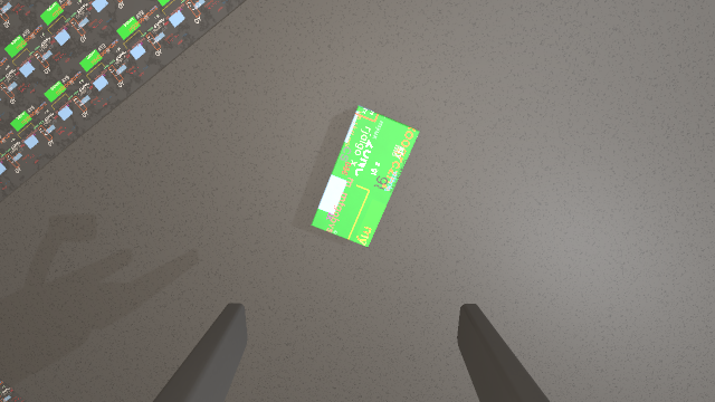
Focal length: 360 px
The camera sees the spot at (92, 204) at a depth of 45.1 centimeters.
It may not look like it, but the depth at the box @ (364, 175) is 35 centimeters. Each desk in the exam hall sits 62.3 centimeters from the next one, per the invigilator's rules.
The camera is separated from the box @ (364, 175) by 35 centimeters.
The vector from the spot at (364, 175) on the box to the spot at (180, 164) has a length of 20.6 centimeters.
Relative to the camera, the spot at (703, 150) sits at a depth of 38.5 centimeters.
